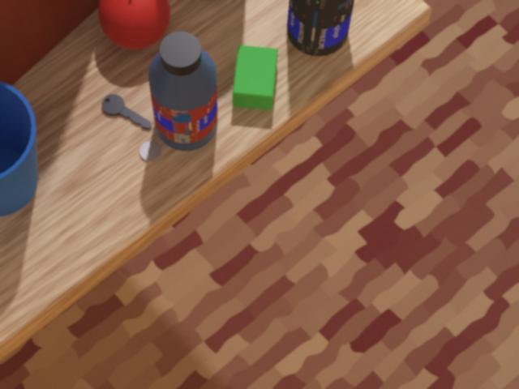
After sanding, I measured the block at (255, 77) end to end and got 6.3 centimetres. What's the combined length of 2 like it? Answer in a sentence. It works out to 12.6 centimetres.
